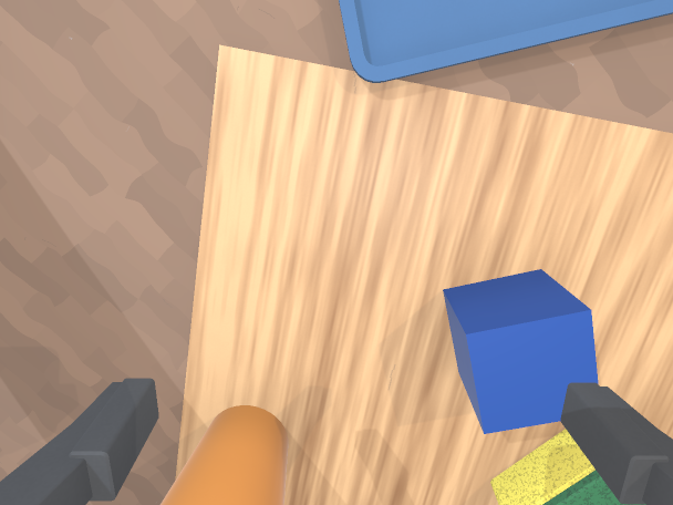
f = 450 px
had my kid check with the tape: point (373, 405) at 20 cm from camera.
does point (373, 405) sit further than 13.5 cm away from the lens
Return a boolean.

true

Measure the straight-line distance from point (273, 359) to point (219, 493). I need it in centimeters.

5.8 cm

